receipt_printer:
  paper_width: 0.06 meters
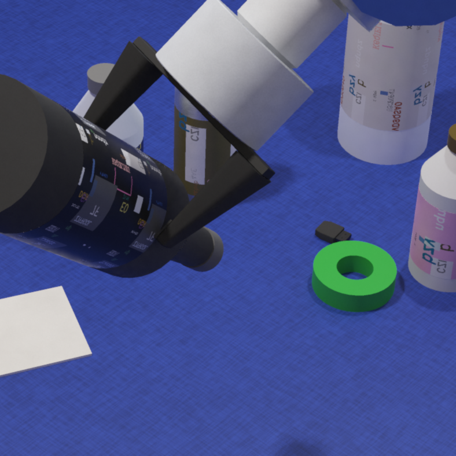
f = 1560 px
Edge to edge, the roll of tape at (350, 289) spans 0.07 meters.
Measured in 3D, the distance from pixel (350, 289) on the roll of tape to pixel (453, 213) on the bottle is 0.11 meters.
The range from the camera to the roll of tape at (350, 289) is 1.32 meters.
